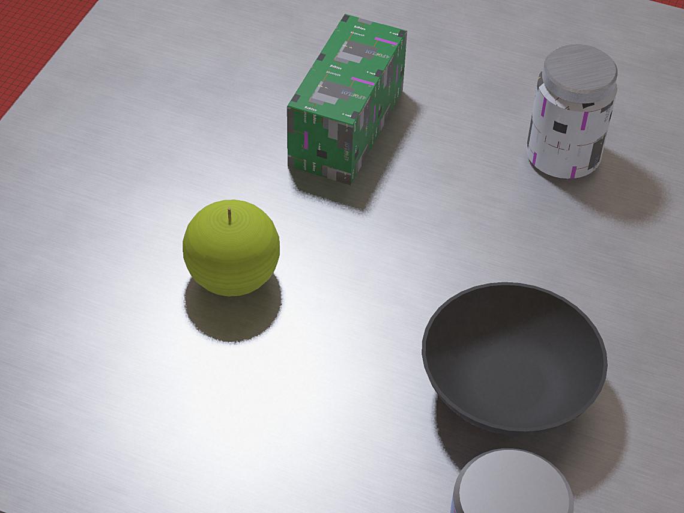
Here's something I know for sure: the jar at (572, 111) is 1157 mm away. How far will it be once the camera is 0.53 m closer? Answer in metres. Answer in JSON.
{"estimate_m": 0.627}

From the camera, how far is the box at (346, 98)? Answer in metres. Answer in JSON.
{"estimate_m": 1.178}

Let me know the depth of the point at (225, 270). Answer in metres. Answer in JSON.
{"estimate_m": 1.079}

